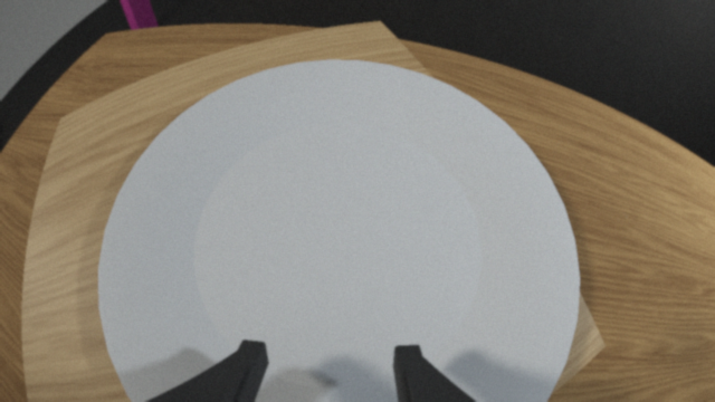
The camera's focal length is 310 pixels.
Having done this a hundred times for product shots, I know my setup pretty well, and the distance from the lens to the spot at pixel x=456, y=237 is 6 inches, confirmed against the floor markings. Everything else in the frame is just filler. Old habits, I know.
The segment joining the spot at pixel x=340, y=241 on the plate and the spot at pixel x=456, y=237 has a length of 2 inches.
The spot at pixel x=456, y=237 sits 6 inches from the camera.
